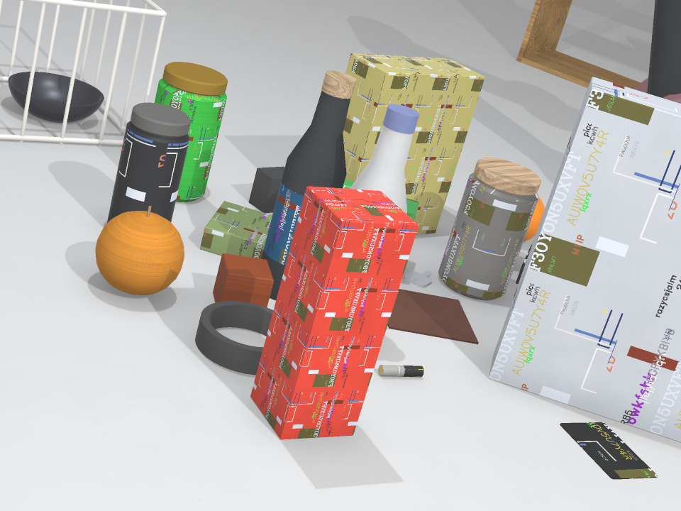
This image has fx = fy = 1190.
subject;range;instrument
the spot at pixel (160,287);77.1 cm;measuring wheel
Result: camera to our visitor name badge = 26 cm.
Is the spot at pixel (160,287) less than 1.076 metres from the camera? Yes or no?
yes
